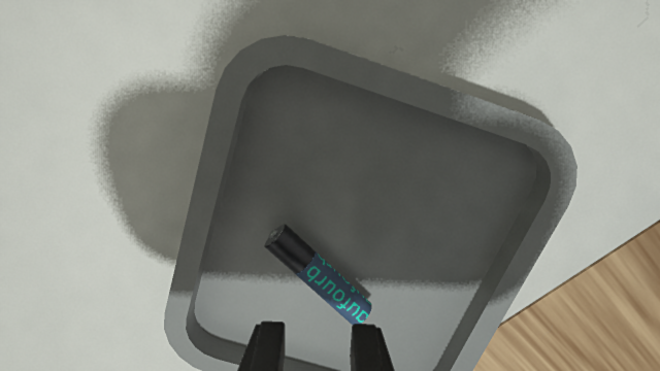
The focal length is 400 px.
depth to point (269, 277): 6 inches
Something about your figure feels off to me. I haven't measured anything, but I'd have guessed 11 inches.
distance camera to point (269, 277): 6 inches
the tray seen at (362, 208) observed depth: 5 inches
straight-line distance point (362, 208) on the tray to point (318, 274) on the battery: 1 inch
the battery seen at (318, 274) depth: 5 inches
